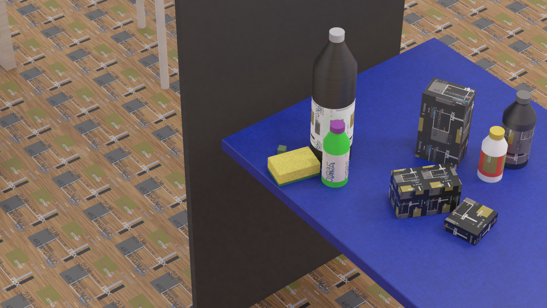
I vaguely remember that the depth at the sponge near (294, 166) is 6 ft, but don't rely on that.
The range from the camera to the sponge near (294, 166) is 7 ft.
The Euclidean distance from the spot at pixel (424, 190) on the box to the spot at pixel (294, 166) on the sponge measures 1 ft.
